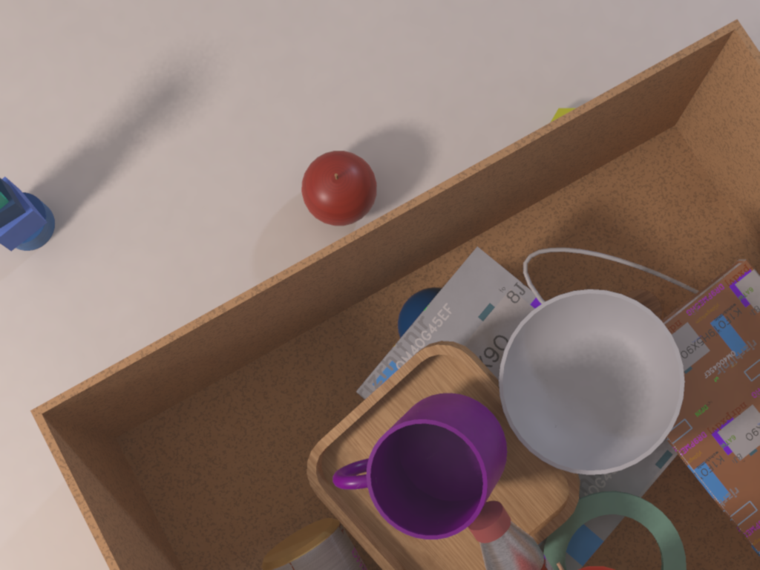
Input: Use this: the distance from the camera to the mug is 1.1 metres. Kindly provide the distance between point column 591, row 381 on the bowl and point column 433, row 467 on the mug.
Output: Around 0.165 metres
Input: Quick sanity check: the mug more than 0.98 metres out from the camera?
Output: Yes
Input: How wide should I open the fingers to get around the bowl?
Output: Around 0.163 metres
